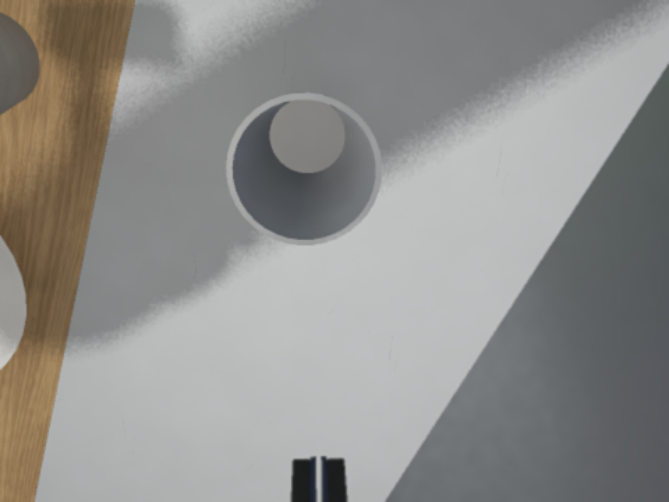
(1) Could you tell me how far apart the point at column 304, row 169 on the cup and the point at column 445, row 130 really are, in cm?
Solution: The distance is about 9 centimeters.
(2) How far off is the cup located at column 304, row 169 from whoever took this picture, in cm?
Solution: About 39 centimeters.
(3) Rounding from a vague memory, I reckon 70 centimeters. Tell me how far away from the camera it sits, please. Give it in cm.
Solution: 39 centimeters, roughly.
